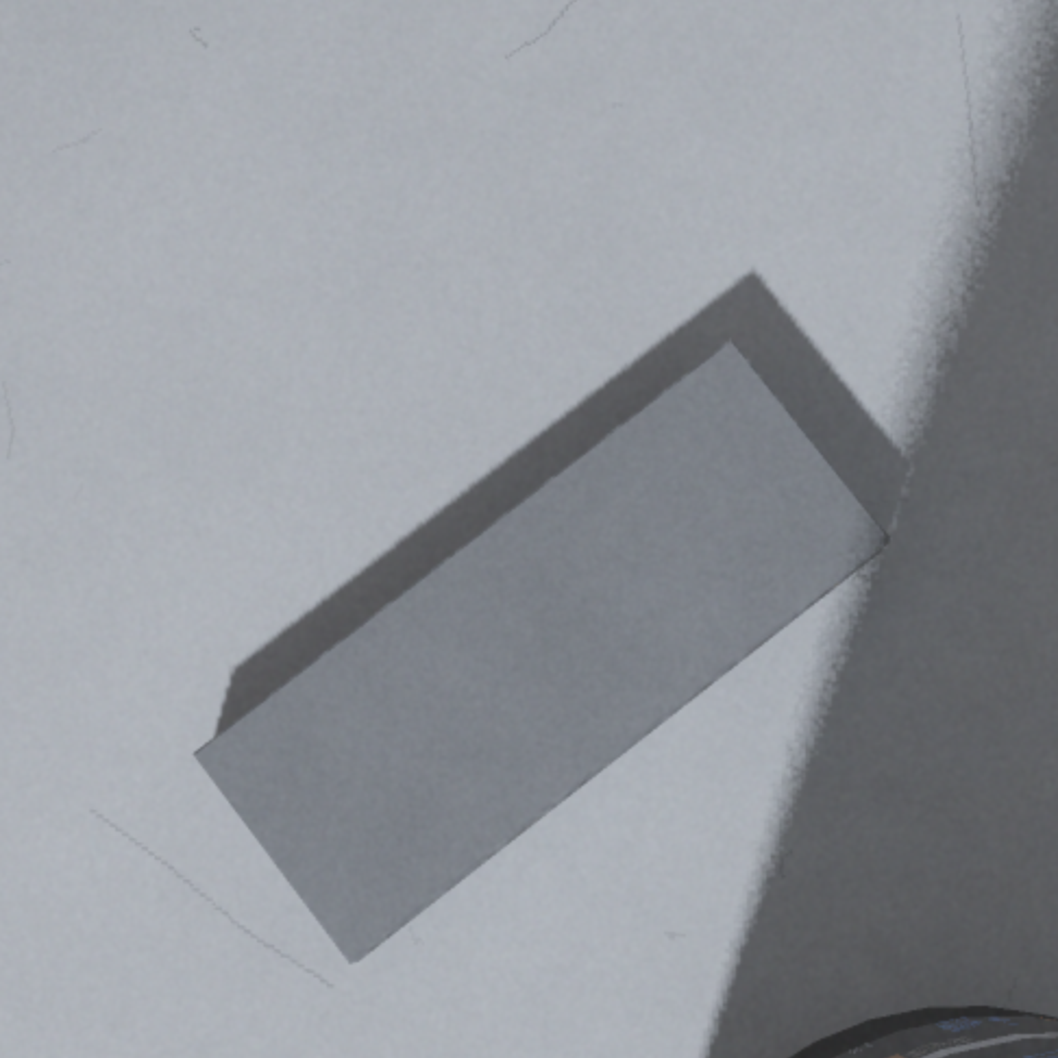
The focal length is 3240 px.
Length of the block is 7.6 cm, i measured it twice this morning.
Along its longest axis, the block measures 7.6 cm.
